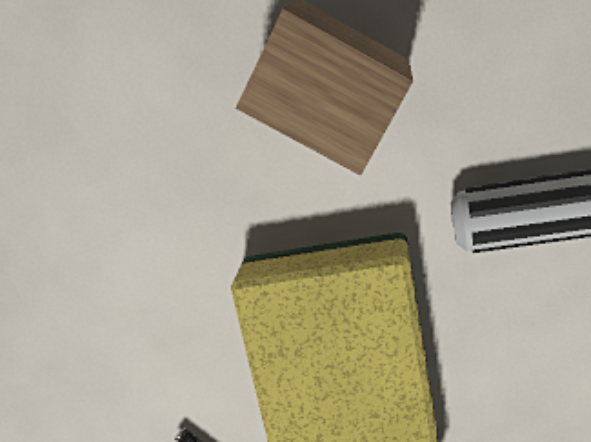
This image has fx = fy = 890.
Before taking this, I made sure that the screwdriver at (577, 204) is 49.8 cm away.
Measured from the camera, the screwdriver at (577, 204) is 49.8 cm away.
